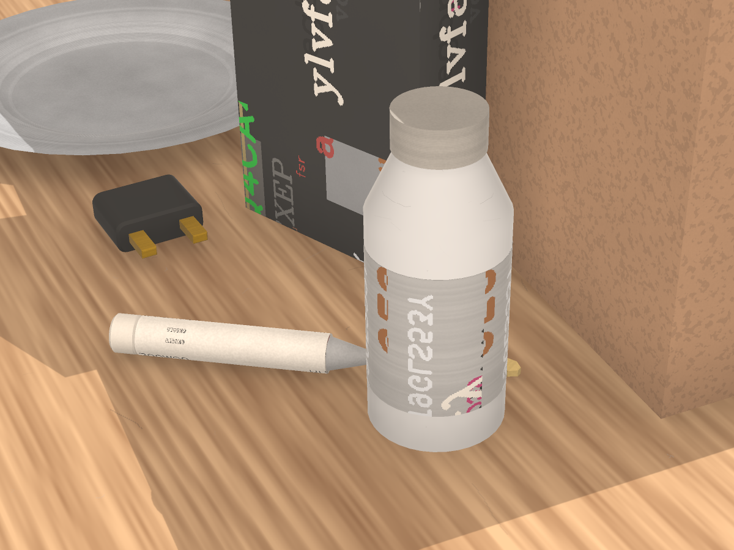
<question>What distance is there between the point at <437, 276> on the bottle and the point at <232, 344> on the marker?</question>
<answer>My estimate is 10.2 centimetres.</answer>
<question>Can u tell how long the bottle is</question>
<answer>Around 12.1 centimetres long.</answer>
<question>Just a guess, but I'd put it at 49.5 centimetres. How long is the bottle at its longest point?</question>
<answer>It comes to about 12.1 centimetres.</answer>
